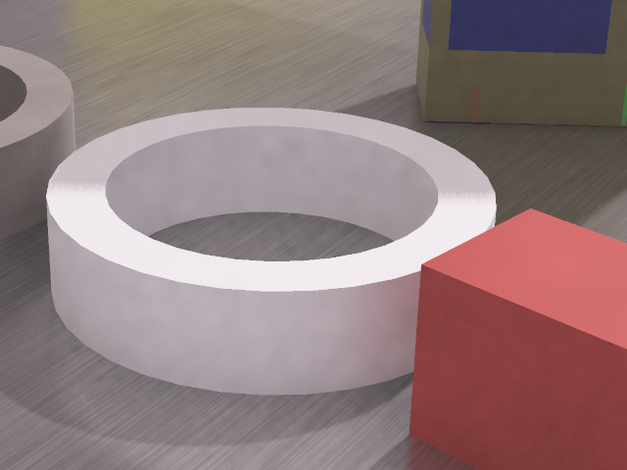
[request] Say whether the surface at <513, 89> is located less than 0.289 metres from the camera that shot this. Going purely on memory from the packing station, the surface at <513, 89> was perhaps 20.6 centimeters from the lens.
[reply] no
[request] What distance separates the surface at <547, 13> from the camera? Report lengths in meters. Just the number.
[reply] 0.418
